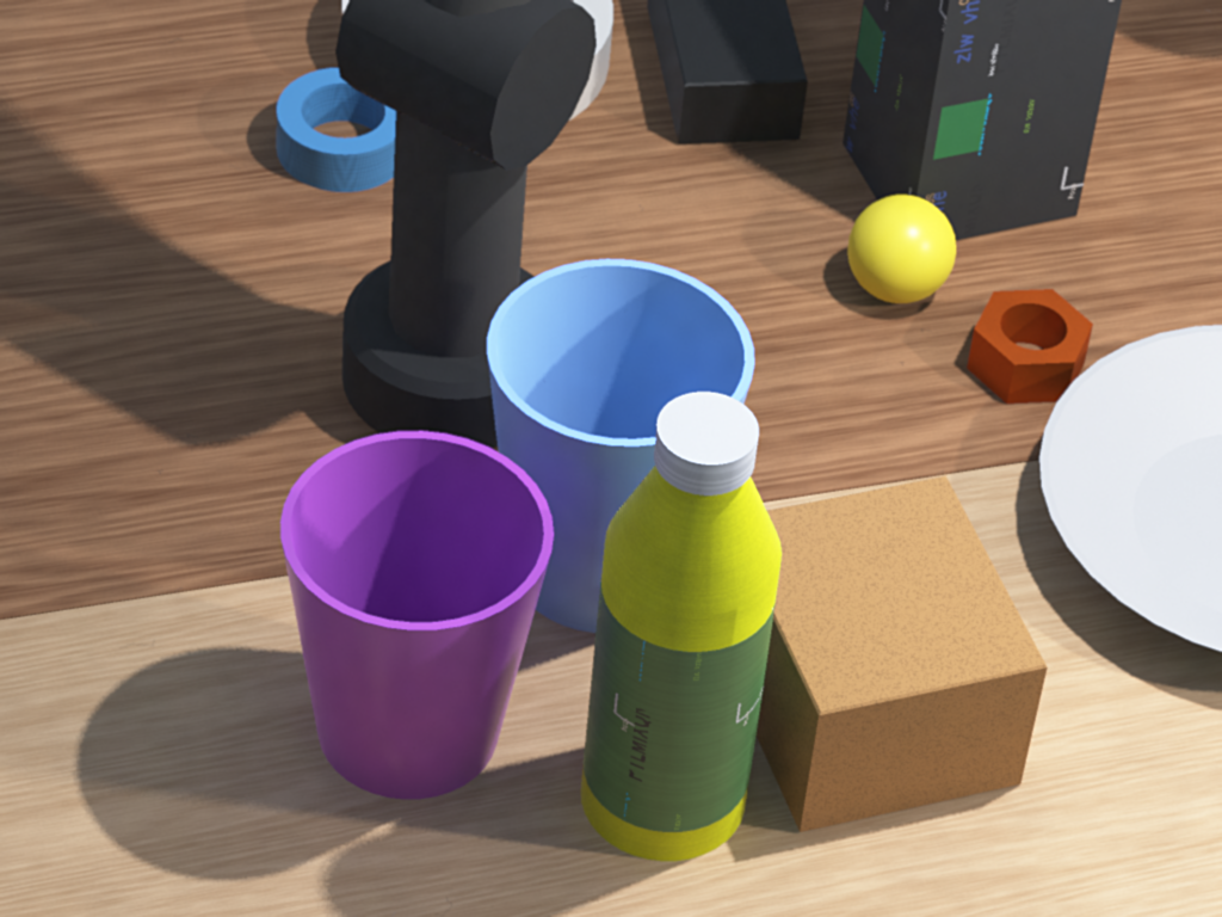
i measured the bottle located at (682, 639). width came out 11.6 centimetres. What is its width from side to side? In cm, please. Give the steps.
Real size = 11.6 cm (given)
So the width is 11.6 cm.
